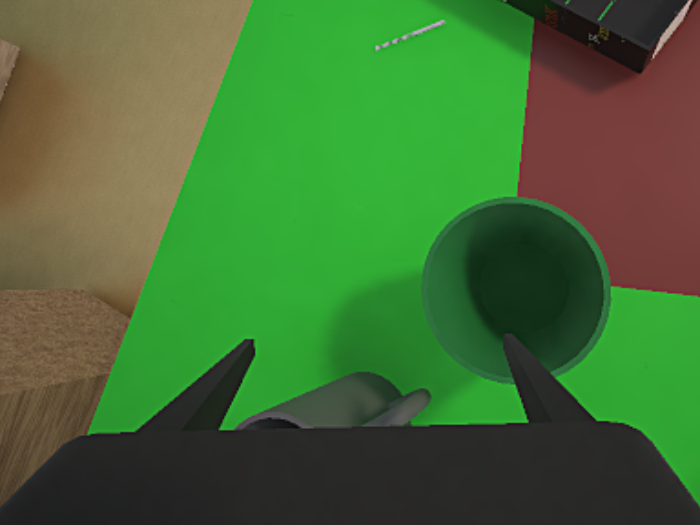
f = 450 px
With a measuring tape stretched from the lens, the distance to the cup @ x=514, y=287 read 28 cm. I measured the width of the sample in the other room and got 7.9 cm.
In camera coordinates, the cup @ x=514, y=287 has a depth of 28 cm.
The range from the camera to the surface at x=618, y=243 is 25.6 cm.
